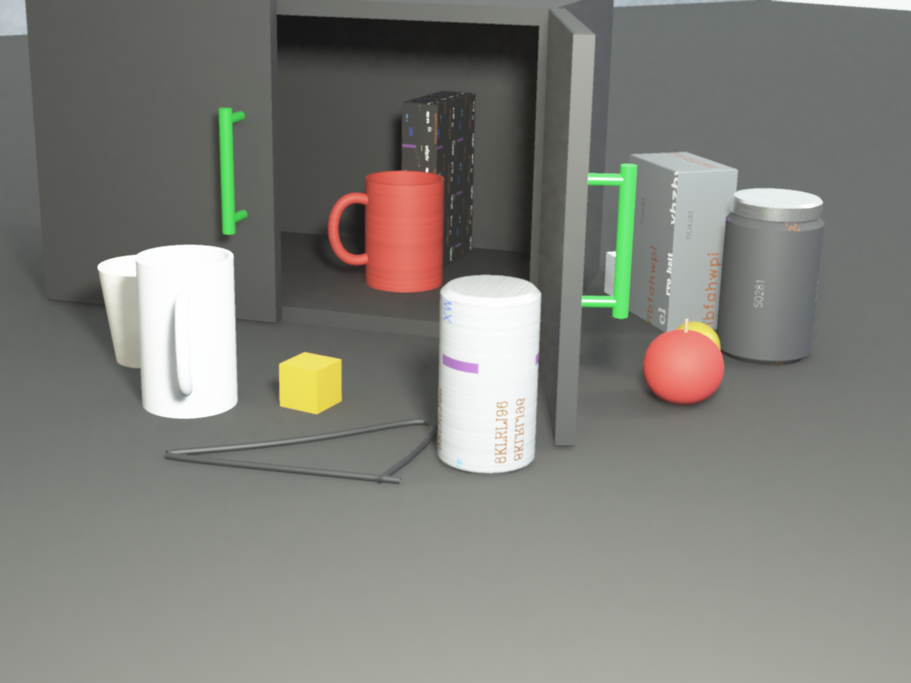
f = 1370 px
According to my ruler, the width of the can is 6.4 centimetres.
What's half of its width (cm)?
3.2 centimetres

